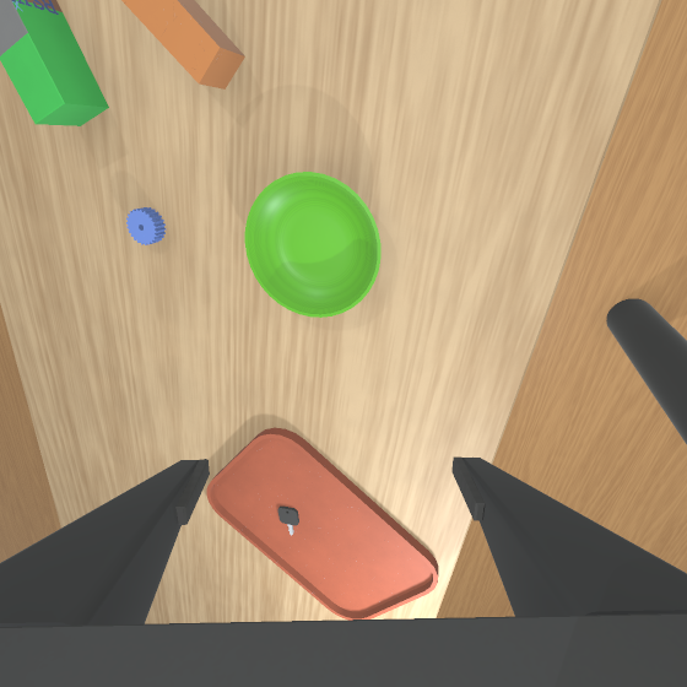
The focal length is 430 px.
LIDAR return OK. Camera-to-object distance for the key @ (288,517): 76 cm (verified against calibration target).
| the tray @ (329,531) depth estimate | 75 cm |
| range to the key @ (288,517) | 76 cm |
